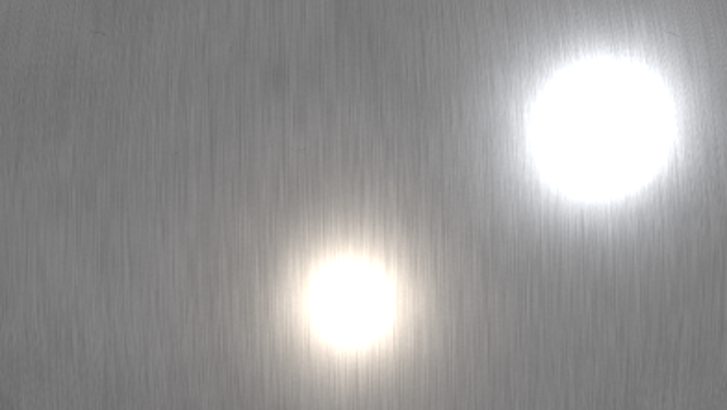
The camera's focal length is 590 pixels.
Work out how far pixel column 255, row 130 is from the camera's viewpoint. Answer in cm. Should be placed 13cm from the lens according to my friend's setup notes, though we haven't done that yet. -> It's about 13.8cm away.
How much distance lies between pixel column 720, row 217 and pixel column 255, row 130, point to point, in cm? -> 12.3cm or so.
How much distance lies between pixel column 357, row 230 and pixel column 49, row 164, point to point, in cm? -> It's about 8cm.
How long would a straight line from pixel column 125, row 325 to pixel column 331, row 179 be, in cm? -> 6.1cm
